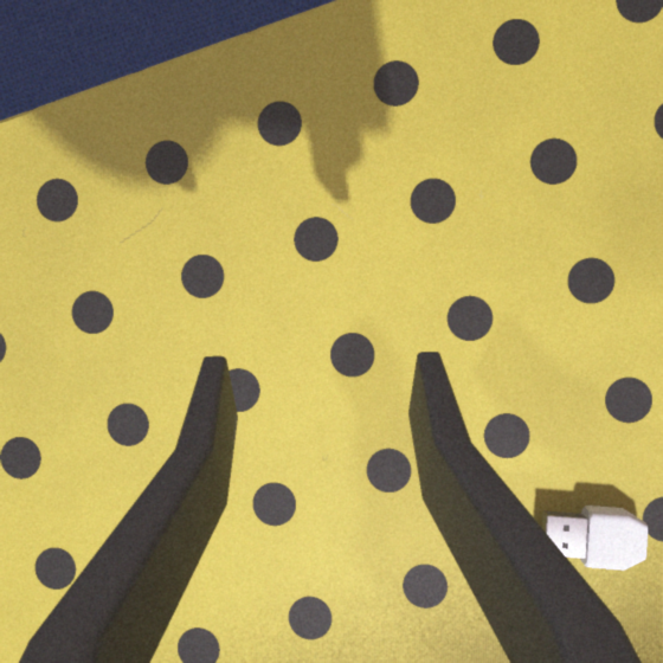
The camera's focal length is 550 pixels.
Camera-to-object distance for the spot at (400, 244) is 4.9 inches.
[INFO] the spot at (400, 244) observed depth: 4.9 inches
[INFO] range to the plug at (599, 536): 4.6 inches
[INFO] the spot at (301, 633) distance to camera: 5 inches
